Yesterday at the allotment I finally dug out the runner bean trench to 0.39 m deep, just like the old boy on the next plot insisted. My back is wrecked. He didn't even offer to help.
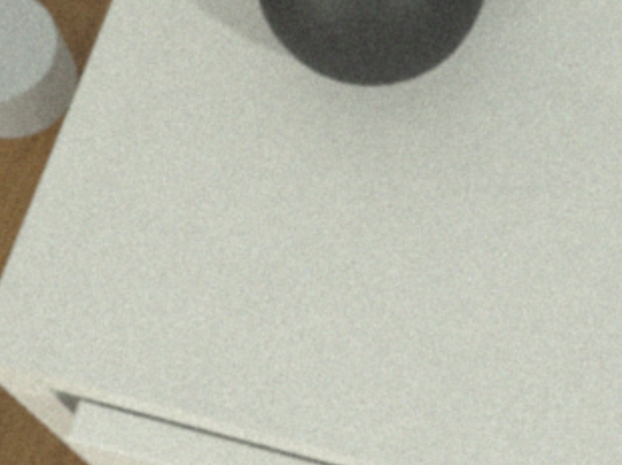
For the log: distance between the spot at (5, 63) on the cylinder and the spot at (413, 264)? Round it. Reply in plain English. Around 0.29 m.
